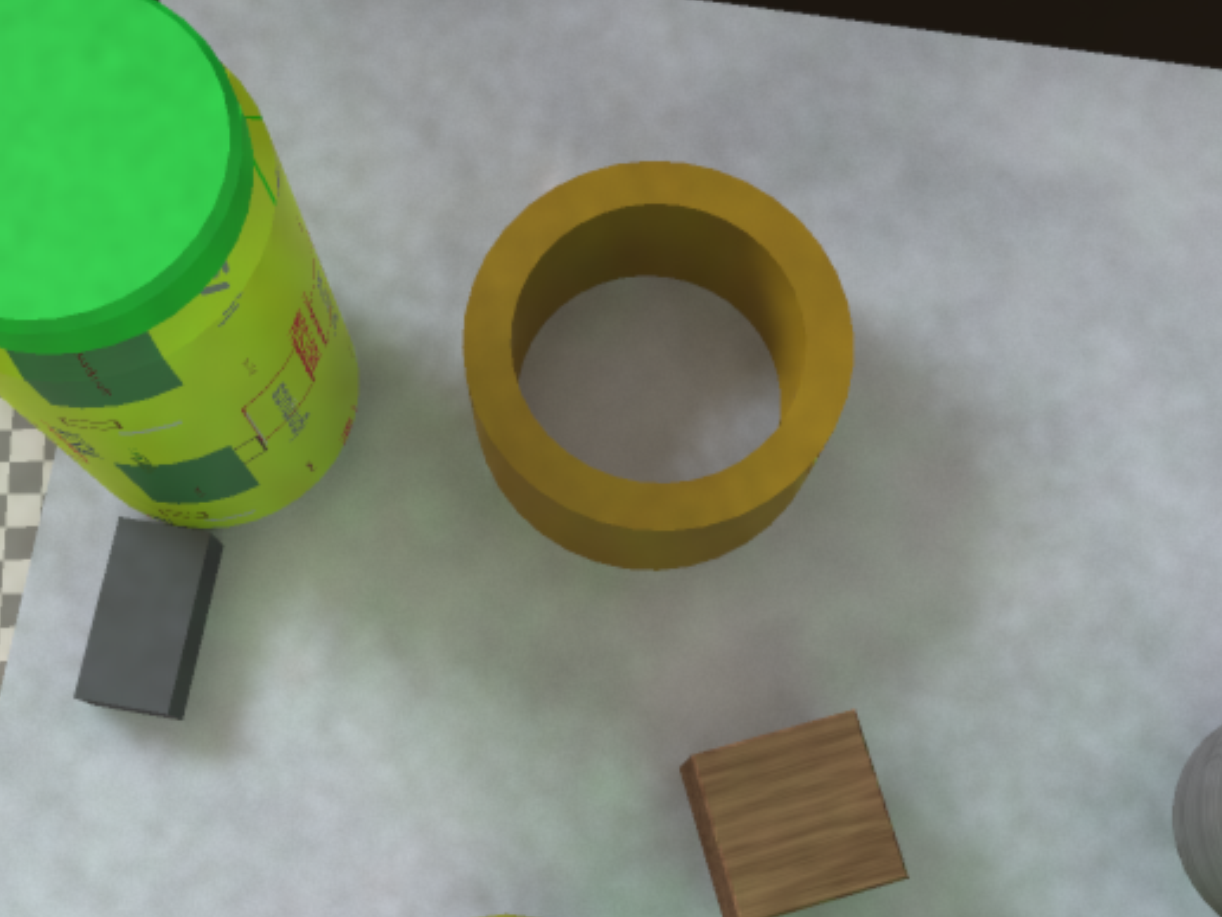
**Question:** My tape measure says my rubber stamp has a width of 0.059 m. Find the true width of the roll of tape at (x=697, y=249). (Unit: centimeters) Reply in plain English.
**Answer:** Close to 9.9 cm.

